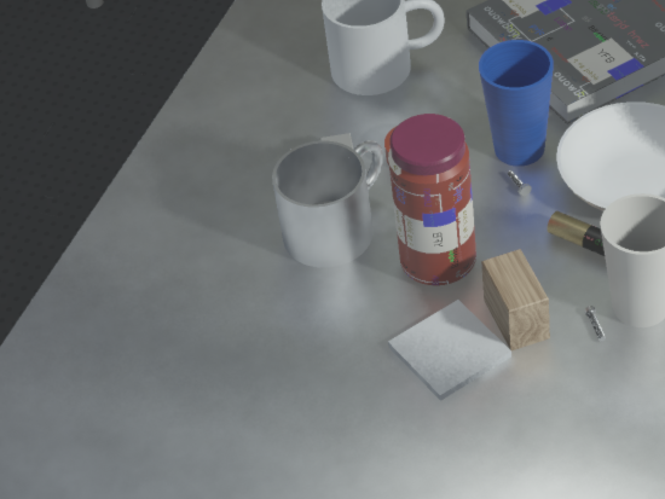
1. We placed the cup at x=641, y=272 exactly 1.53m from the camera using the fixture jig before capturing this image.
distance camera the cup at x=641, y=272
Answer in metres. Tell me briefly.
Depth: 1.53m.
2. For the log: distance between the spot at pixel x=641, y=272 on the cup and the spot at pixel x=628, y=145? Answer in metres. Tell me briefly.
It comes to 0.23m.
